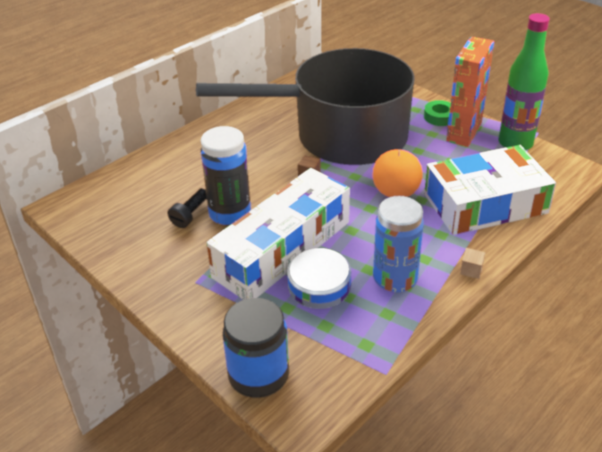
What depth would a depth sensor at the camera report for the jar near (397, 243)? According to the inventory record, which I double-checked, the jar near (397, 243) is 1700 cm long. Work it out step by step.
1700 cm can't be right, so I'll go by the picture.
Real span ~ 13.1 cm
Endpoints: (394, 291), (401, 196)
Span in the image = sqrt((401 - 394)**2 + (291 - 196)**2) = 95 px
Focal length ~ 710 px
Distance from the camera = focal length * real span / span in the image = 710 * 13.1 / 95 = 97.9 cm
